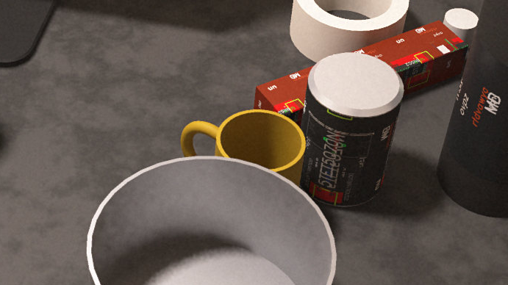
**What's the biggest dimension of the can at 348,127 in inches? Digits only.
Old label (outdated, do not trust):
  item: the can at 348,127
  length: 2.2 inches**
5

